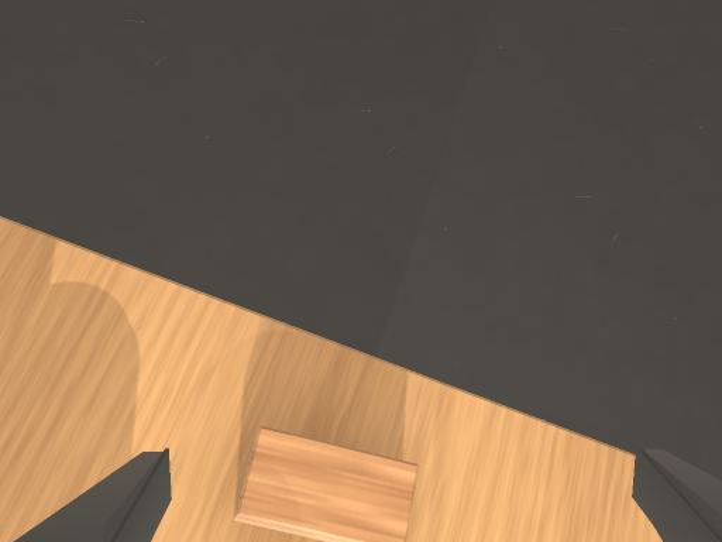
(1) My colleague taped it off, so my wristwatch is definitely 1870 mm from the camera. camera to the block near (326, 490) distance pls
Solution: About 313 mm
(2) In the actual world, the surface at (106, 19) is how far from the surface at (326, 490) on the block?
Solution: About 1059 mm
